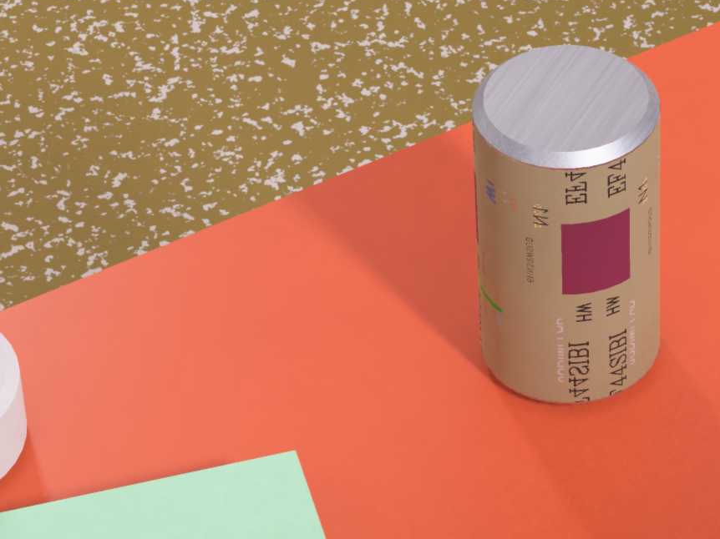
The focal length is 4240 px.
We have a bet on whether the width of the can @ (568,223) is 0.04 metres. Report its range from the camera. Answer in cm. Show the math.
Actual size ≈ 6.5 cm
Edges: (476, 224), (659, 224)
Apparent size = 659 − 476 = 183 px
Distance = focal length × actual size ÷ apparent size = 4240 × 6.5 ÷ 183 = 150.6 cm
